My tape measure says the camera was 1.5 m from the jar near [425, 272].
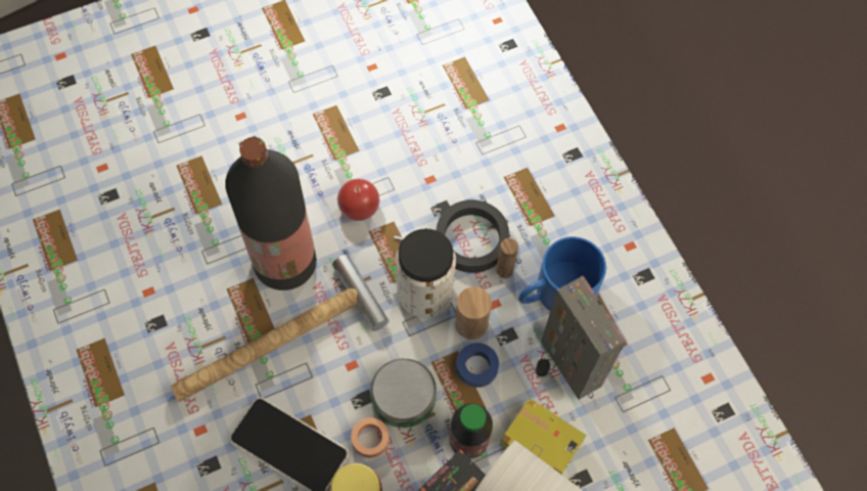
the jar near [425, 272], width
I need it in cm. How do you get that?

Distance from the camera = 150.0 cm (from the question)
Edges: (397, 272), (454, 272)
Size in the image = 454 - 397 = 57 px
Focal length: about 1050 px
Real size = distance from the camera * size in the image / focal length = 150.0 * 57 / 1050 = 8.1 cm
